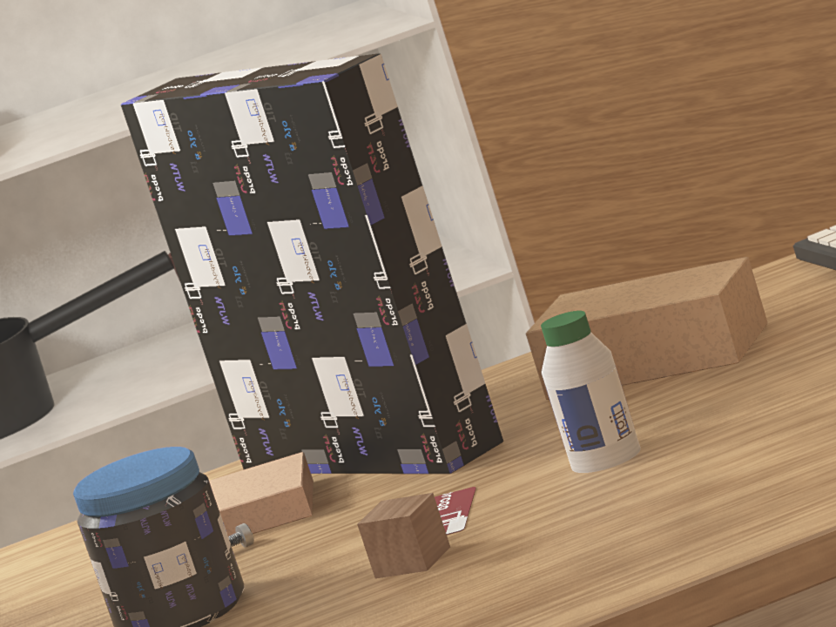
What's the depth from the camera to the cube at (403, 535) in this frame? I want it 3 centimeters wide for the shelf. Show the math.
Real size ~ 5.2 cm
Opposite edges: (365, 548), (443, 523)
Size in pixels = sqrt((443 - 365)**2 + (548 - 523)**2) = 82 px
Focal length ~ 3600 px
Depth = focal length * real size / size in pixels = 3600 * 5.2 / 82 = 228.3 cm
